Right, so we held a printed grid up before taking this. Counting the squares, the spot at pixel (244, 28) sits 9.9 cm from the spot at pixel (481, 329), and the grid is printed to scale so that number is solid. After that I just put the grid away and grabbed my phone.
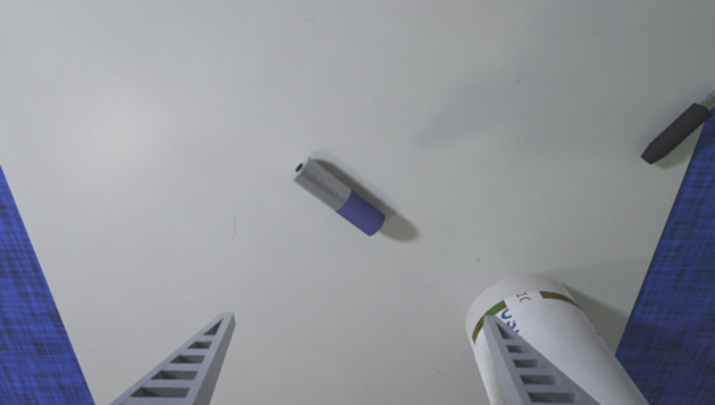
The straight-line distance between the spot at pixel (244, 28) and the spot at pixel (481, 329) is 9.9 cm.
